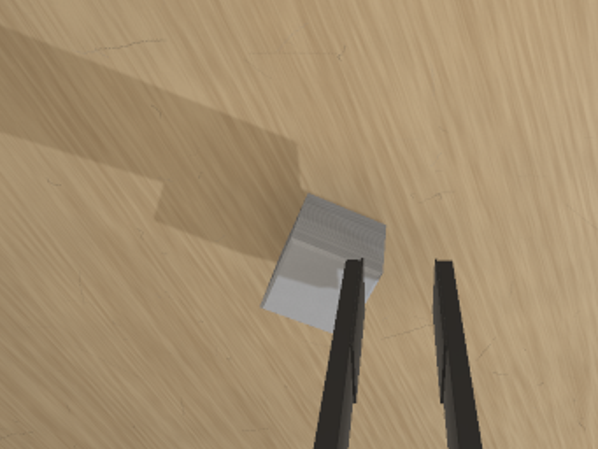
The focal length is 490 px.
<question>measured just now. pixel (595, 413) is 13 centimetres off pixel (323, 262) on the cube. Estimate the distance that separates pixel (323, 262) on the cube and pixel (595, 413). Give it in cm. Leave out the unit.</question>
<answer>13</answer>
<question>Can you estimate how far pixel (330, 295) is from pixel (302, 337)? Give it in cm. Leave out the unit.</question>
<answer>5</answer>
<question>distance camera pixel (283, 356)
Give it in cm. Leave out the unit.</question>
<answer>18.3</answer>
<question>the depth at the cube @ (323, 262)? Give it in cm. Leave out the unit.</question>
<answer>12.6</answer>
